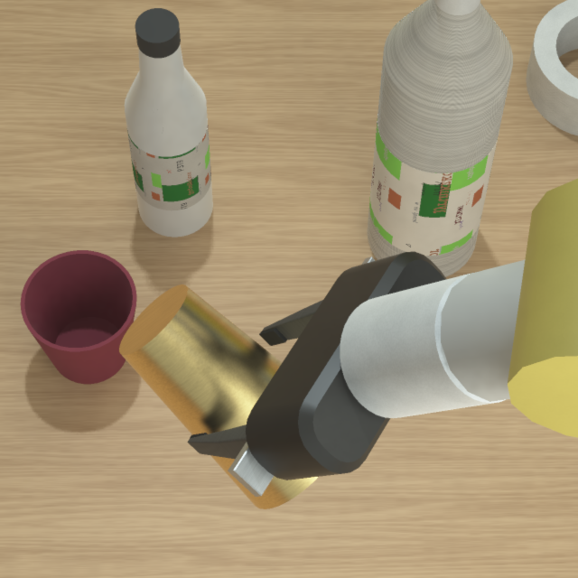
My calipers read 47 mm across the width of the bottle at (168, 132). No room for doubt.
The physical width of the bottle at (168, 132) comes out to 47 mm.
